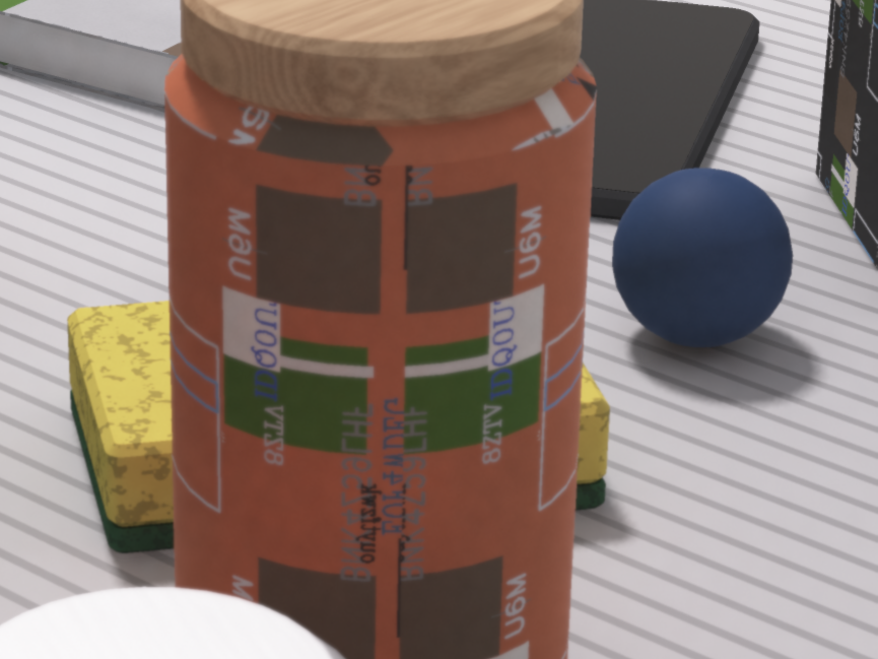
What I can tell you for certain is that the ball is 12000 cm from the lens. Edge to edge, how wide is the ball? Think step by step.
12000 cm can't be right, so I'll go by the picture.
Depth ~ 71.4 cm
Endpoints: (612, 257), (792, 257)
Span in pixels = 792 - 612 = 180 px
Focal length ~ 3030 px
Physical span = depth * span in pixels / focal length = 71.4 * 180 / 3030 = 4.2 cm
